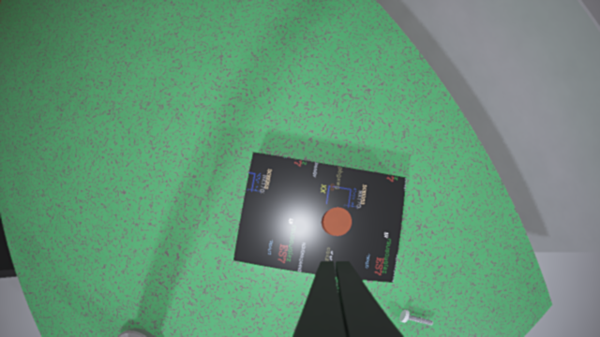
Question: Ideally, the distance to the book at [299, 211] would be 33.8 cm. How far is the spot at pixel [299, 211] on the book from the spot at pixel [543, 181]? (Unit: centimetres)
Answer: Approximately 59.7 cm.

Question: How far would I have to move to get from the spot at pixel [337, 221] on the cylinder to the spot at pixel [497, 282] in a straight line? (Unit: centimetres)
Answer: I'd say 33.1 cm.

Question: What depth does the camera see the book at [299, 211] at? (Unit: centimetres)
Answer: Depth: 39.3 cm.

